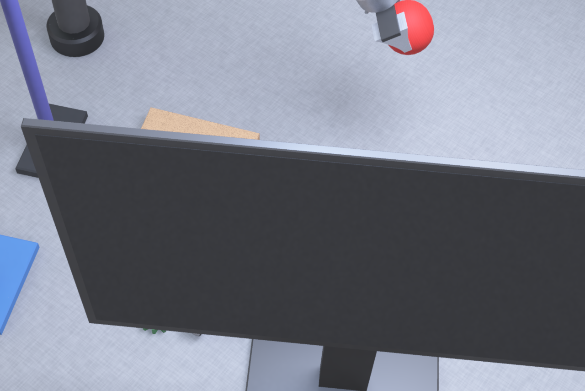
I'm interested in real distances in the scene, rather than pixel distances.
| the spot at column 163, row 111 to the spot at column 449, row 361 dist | 49.7 centimetres. |
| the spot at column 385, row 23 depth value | 105.7 centimetres. |
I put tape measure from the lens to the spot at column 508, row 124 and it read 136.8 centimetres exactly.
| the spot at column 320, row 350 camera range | 115.7 centimetres. |
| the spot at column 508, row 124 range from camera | 136.8 centimetres. |
